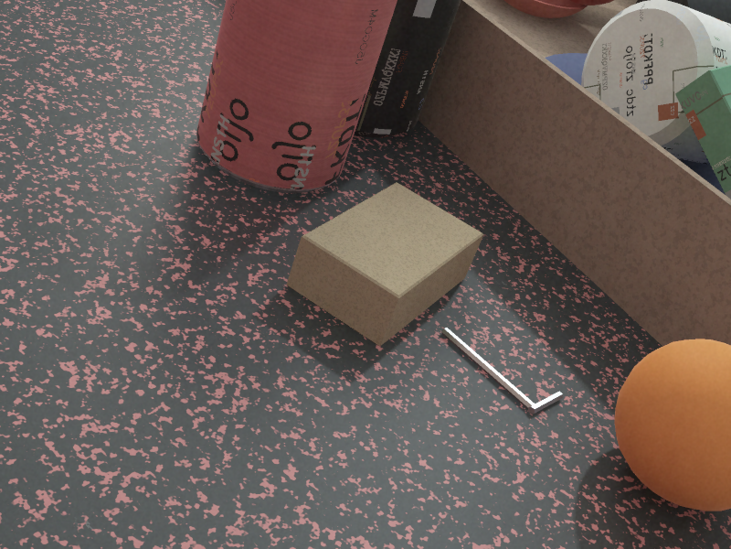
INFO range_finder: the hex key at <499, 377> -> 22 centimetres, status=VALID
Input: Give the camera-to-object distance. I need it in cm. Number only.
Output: 22
